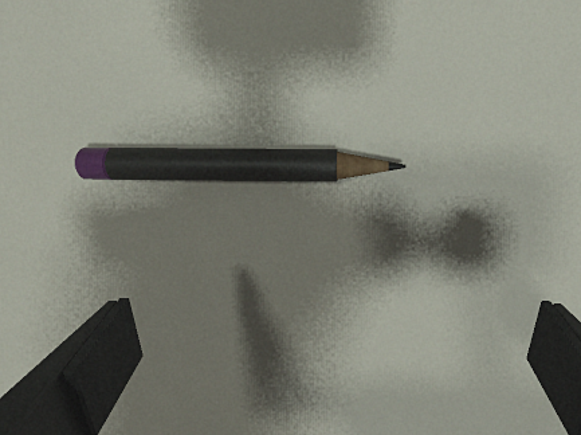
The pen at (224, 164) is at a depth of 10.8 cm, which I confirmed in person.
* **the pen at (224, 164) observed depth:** 10.8 cm.
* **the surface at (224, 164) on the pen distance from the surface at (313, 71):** 3.4 cm.
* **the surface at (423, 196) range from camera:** 11.2 cm.
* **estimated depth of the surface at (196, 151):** 11.1 cm.
